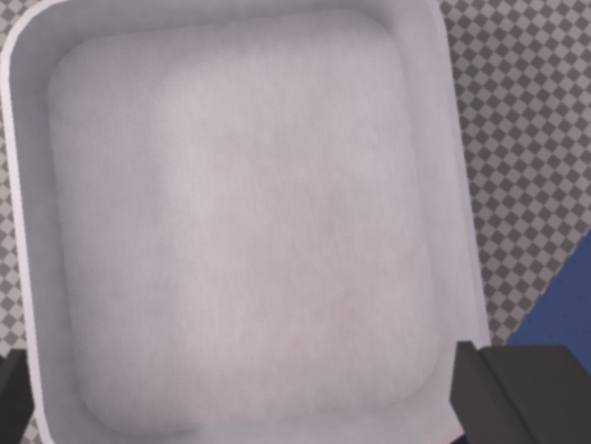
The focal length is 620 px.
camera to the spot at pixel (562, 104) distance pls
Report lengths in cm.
50.5 cm.
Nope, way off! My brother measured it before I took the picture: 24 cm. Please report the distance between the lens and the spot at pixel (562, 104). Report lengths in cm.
24 cm.
